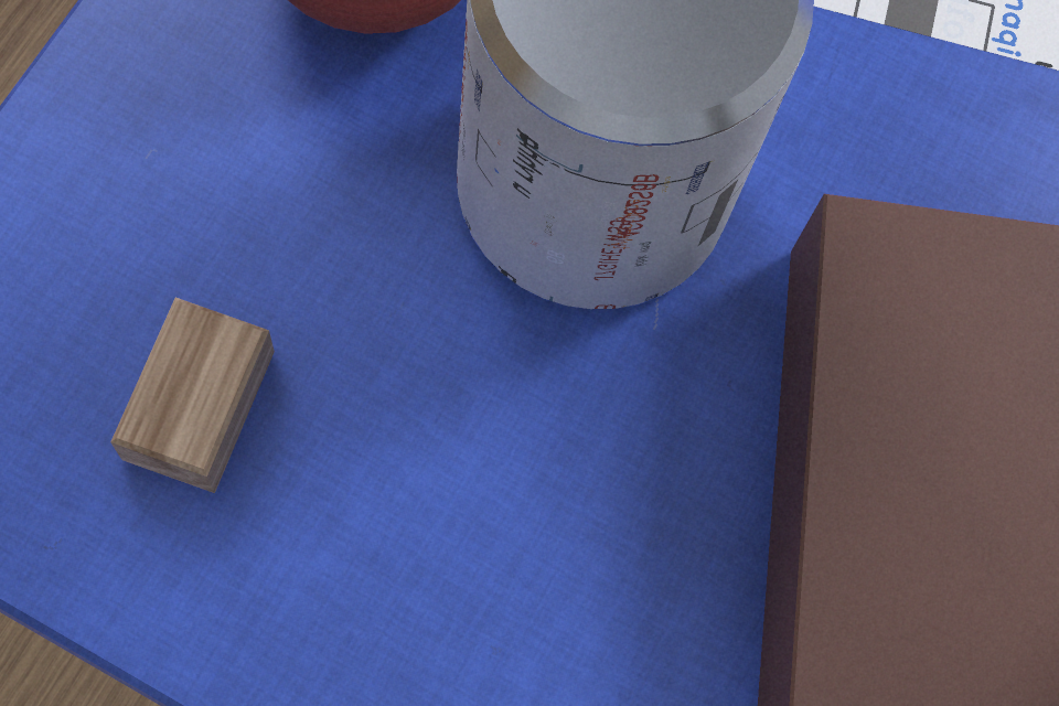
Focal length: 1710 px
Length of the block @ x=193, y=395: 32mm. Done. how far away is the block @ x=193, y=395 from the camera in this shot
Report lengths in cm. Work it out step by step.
Physical size ≈ 3.2 cm (from the question)
Edges: (160, 473), (226, 315)
Size in the image = √((226 − 160)² + (473 − 315)²) = 171 px
Distance = focal length × physical size / size in the image = 1710 × 3.2 / 171 = 32.0 cm
